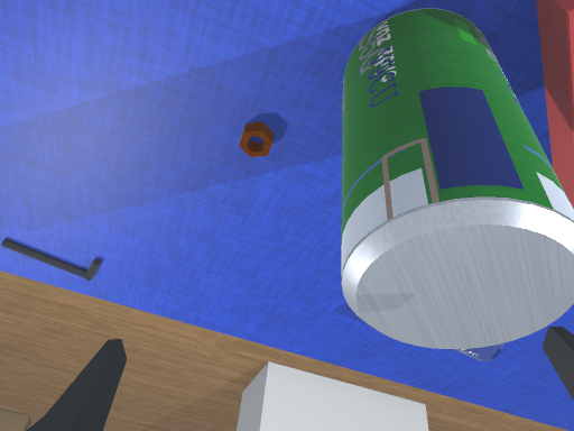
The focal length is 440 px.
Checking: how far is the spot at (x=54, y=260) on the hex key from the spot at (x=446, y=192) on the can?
Just about 31.5 centimeters.
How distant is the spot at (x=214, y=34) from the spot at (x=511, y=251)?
About 15.7 centimeters, straight-line.
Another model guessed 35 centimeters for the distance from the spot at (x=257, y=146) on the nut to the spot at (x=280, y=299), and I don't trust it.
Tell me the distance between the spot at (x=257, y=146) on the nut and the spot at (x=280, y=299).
About 14.9 centimeters, straight-line.
